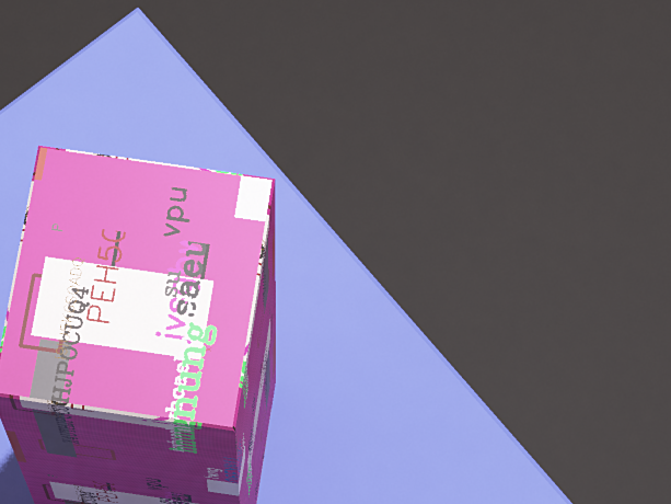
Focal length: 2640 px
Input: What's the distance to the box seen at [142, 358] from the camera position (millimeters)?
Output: About 725 millimetres.
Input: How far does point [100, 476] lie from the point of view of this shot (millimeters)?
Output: About 798 millimetres.
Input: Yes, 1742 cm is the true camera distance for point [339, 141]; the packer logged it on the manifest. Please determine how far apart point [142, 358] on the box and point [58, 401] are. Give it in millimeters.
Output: About 26 millimetres.
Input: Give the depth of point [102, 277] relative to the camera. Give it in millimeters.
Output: About 732 millimetres.
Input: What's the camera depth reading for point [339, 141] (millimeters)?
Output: 1742 cm can't be right. It looks like about 1742 millimetres.
